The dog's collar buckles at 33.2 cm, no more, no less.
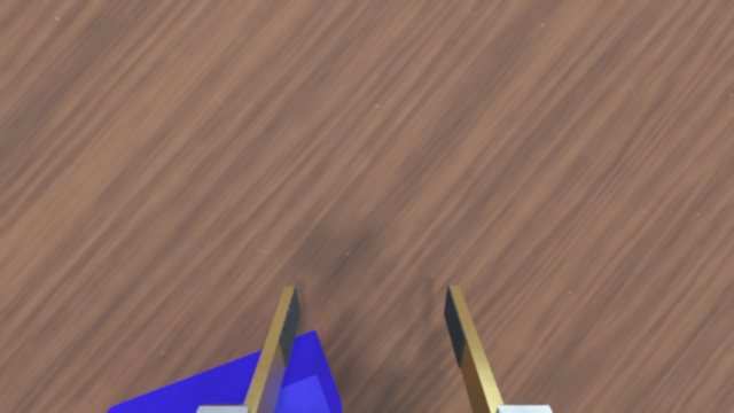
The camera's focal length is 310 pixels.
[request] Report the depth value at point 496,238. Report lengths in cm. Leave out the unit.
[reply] 18.5
